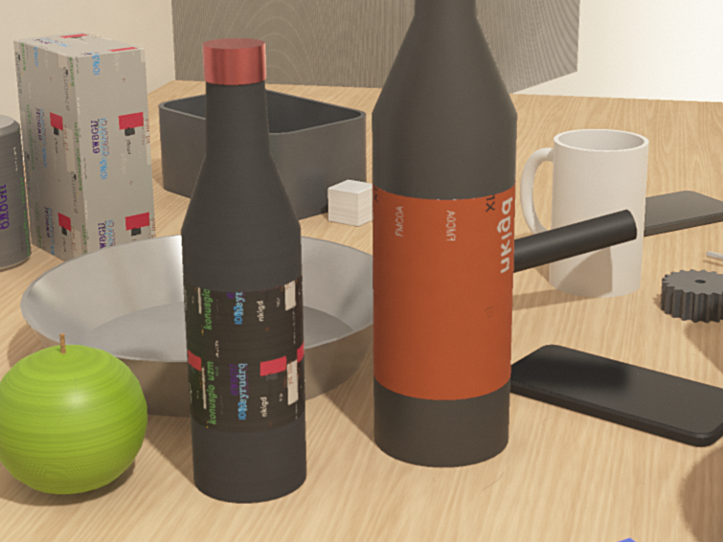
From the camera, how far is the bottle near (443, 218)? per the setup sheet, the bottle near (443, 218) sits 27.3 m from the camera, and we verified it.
Roughly 27.3 inches. The 27.3 m figure must have the wrong number or unit.

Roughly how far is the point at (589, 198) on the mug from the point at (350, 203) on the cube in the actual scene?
~9.8 inches.

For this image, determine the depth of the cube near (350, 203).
~45.1 inches.

